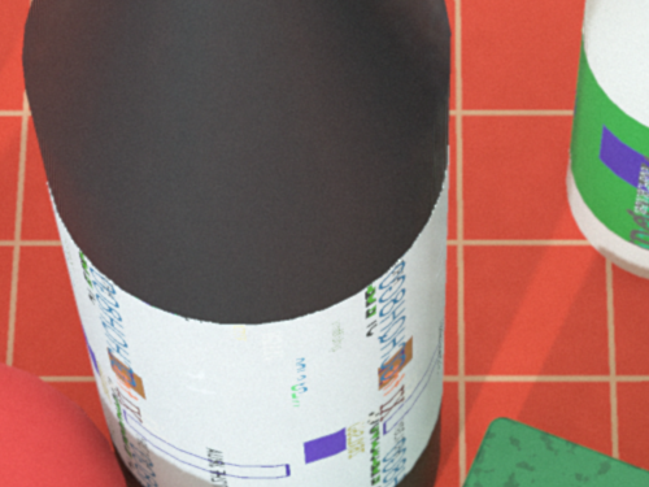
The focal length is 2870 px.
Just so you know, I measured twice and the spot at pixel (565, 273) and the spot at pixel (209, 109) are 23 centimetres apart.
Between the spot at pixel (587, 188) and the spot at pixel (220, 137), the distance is 21 centimetres.
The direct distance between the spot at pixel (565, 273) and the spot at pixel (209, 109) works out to 23 centimetres.
